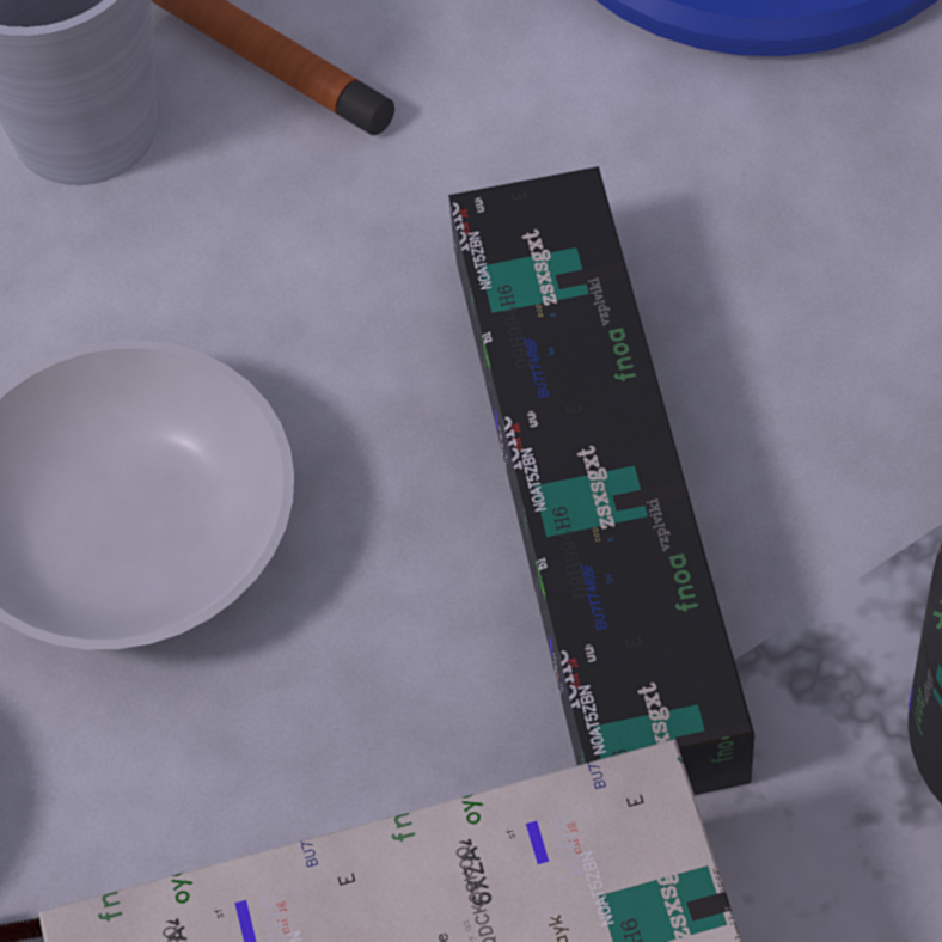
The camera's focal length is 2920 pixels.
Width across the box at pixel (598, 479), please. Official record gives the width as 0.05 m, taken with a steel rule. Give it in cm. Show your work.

True size ≈ 5.0 cm (your figure)
So the width is 5.0 cm.
